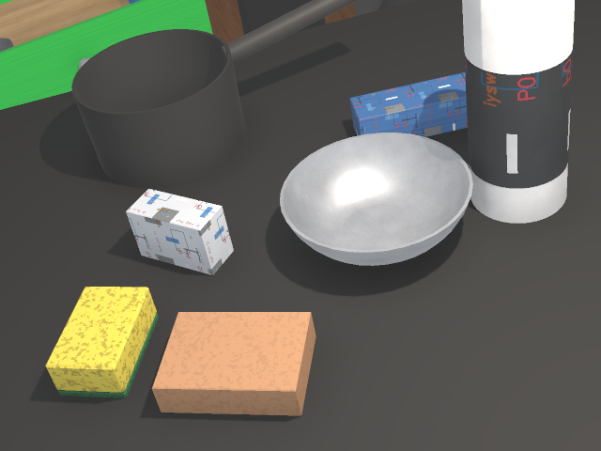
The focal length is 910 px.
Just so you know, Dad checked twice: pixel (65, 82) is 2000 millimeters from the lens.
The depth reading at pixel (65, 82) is 2000 millimeters.
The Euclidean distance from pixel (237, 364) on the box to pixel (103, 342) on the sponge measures 134 millimeters.
